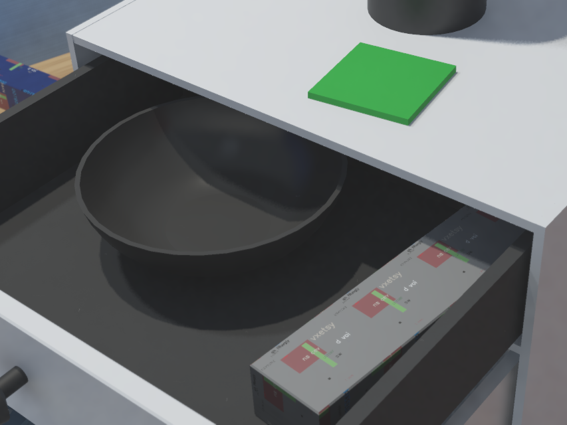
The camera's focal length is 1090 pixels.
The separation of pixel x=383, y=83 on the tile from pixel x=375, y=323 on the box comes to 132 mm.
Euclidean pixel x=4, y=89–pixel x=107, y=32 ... 506 mm
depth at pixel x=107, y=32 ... 599 mm
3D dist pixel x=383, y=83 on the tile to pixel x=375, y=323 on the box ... 132 mm
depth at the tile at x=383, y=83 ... 534 mm
